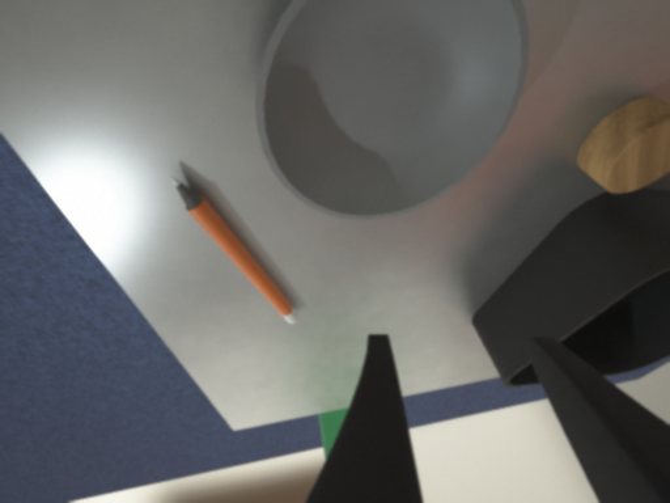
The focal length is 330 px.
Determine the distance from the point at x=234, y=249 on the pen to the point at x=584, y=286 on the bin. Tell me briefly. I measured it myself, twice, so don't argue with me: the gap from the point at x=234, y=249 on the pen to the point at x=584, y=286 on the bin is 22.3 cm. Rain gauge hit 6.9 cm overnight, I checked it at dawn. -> Straight line: 22.3 cm.
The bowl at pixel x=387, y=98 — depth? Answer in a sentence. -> The depth is 14.2 cm.
